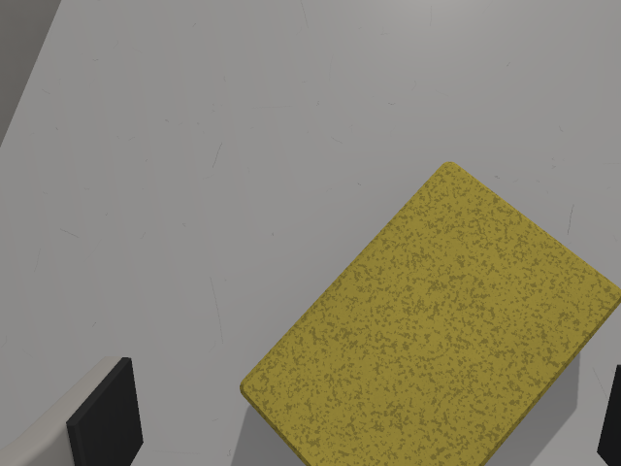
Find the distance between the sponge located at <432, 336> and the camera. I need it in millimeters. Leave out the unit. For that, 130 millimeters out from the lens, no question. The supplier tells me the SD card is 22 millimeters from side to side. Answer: 130
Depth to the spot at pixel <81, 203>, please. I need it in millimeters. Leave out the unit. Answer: 184
